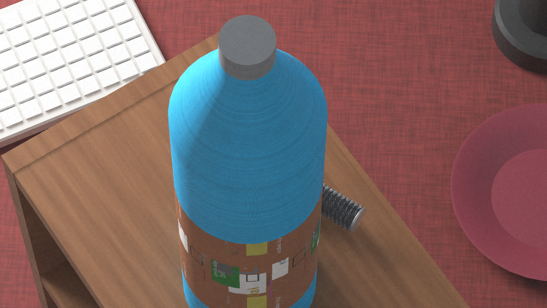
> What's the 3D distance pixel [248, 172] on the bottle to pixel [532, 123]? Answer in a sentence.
They're about 72.9cm apart.
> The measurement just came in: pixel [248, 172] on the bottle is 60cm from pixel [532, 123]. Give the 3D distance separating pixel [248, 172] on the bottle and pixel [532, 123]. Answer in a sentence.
I get 60cm.
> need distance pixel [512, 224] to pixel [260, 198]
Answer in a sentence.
I get 54.8cm.
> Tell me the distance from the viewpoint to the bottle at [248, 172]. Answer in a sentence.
That's 82.4cm.
